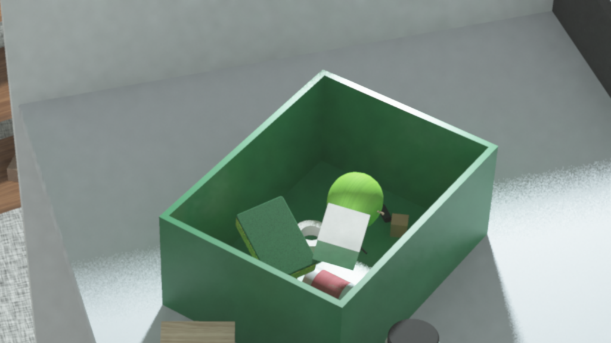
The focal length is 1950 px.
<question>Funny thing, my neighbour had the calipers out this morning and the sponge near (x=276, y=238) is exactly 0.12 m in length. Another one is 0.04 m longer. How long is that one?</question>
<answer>0.16 m</answer>
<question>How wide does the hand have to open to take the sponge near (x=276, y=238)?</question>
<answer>0.08 m</answer>
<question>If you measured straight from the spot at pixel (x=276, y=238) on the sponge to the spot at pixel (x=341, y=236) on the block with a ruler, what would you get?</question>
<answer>0.11 m</answer>
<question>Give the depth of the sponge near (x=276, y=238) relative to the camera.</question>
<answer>2.81 m</answer>
